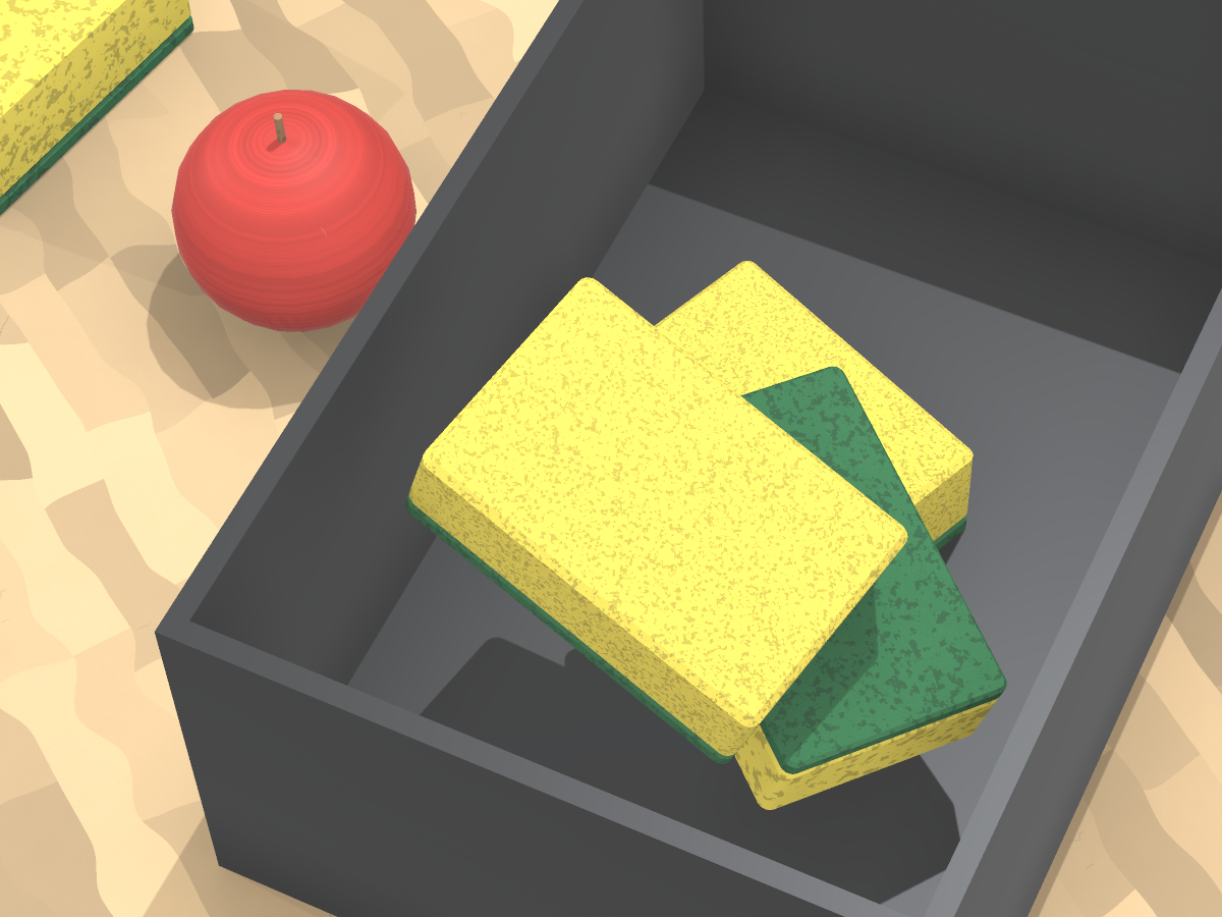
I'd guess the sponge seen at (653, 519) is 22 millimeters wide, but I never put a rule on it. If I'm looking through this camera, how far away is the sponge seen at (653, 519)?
about 832 millimeters

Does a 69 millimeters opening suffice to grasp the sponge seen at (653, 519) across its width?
no

